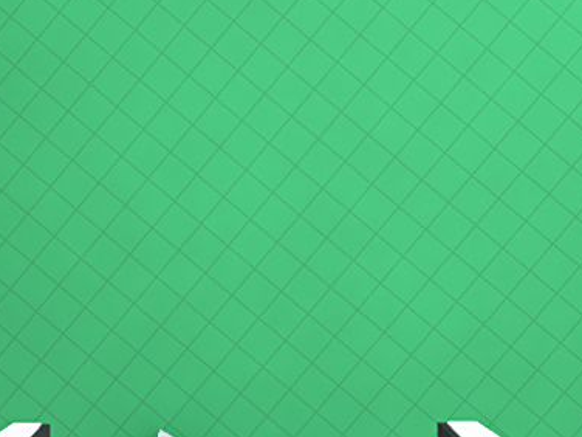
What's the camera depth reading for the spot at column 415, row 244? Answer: About 8 inches
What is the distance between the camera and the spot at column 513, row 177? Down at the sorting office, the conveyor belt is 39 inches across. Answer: About 8.2 inches
